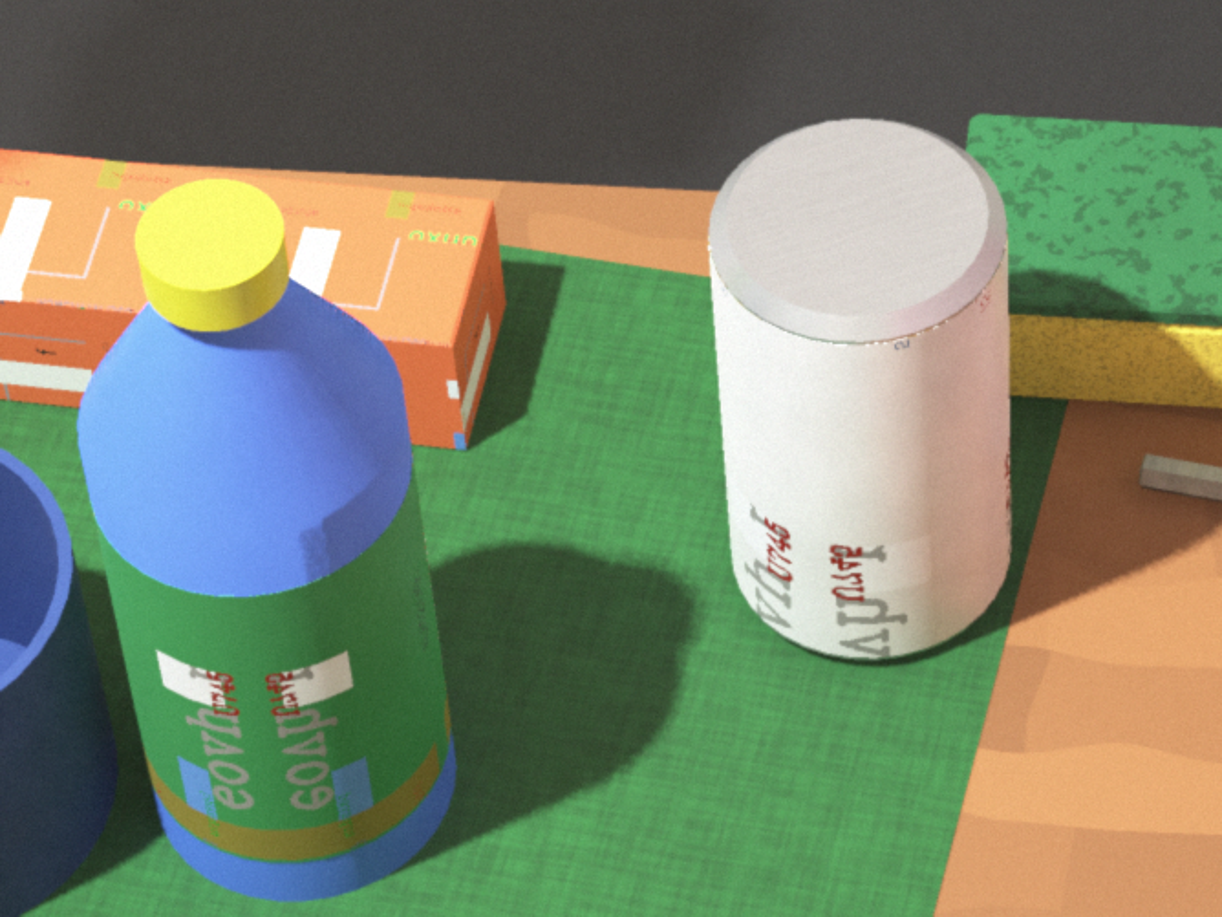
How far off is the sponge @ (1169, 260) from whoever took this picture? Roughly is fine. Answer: 1.29 m
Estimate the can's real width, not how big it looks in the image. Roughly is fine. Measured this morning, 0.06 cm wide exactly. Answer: That 0.06 cm doesn't fit this picture. I'd estimate 0.06 m.
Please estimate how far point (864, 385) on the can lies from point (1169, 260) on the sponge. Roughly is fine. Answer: 0.13 m
